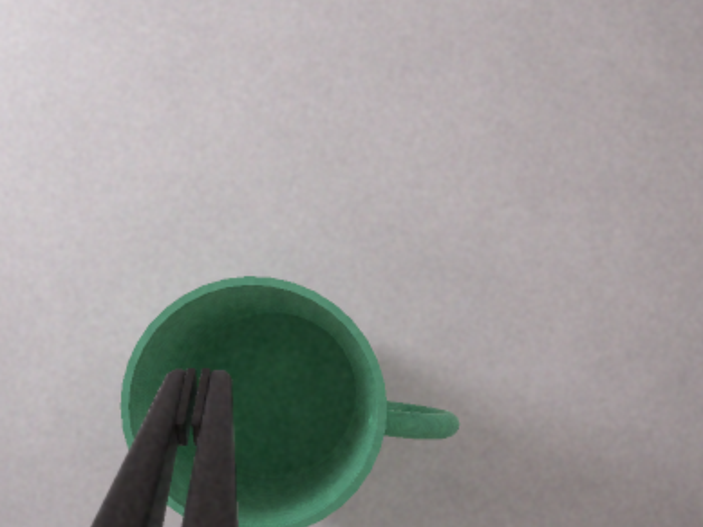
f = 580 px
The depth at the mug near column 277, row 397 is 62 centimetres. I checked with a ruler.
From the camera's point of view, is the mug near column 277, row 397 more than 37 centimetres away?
yes
